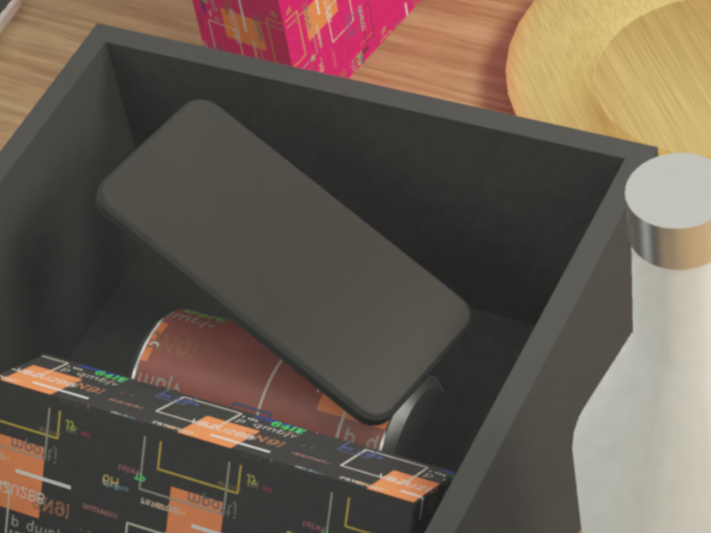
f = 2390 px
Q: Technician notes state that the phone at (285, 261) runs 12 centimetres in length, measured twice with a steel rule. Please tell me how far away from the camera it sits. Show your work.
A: Real size = 12.0 cm (from the question)
Edge pixels: (142, 144), (428, 375)
Size in pixels = √((428 − 142)² + (375 − 144)²) = 368 px
Distance = focal length × real size / size in pixels = 2390 × 12.0 / 368 = 77.9 cm
